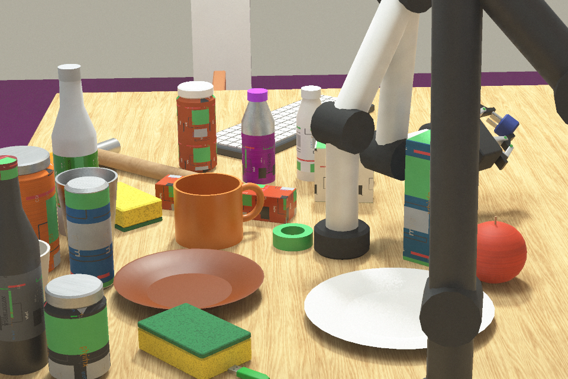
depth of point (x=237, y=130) Roughly 6.8 feet.
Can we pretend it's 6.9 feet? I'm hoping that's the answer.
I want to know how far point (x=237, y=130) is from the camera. About 6.8 feet.
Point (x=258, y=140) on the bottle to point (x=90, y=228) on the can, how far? Roughly 1.3 feet.
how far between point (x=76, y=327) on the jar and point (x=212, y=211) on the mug approx 1.3 feet
